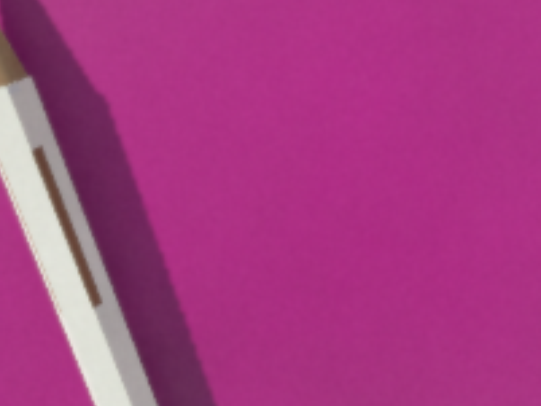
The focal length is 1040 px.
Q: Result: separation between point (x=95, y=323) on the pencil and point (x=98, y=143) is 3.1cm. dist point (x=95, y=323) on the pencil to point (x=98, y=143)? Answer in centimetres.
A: 3.1cm
